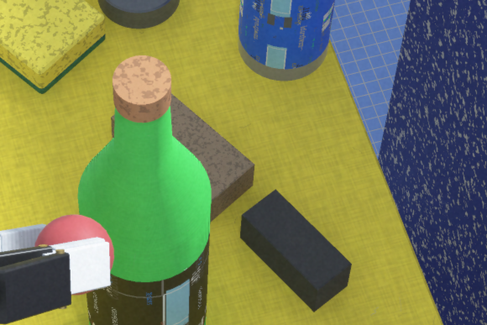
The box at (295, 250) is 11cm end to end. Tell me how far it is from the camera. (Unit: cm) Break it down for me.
Real span: about 11.0 cm (as stated)
Endpoints: (252, 206), (337, 293)
Span in the image = sqrt((337 - 252)^2 + (293 - 206)^2) = 122 px
Focal length: about 1780 px
Depth = focal length * real span / span in the image = 1780 * 11.0 / 122 = 160.5 cm
